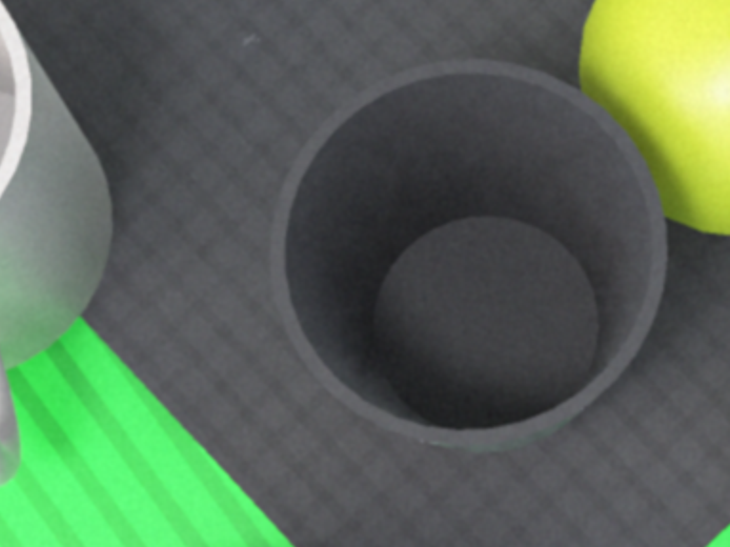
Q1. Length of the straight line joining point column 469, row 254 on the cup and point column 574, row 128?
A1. roughly 6.7cm

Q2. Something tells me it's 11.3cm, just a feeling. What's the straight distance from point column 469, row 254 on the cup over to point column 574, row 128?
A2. It comes to 6.7cm.

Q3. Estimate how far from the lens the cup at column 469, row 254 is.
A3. It's about 72.2cm away.

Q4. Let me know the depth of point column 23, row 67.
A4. Looks like 64.1cm.

